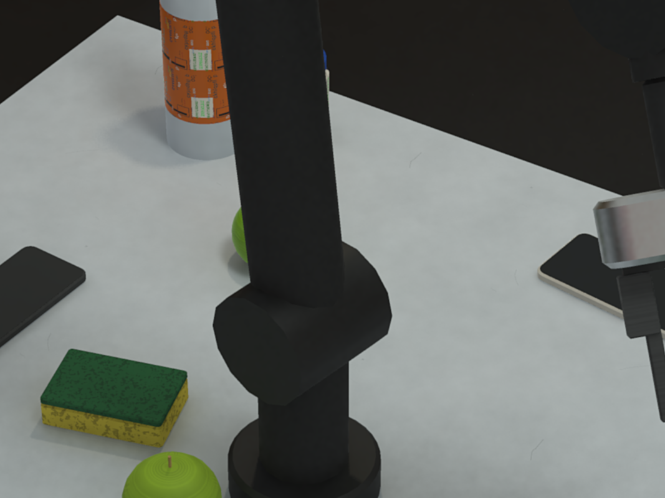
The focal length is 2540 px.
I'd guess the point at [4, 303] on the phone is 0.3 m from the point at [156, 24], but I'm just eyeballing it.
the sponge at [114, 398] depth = 2 m.
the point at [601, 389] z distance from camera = 2.1 m.
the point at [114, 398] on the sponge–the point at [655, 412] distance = 0.4 m.
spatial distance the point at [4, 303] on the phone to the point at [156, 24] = 1.6 m.
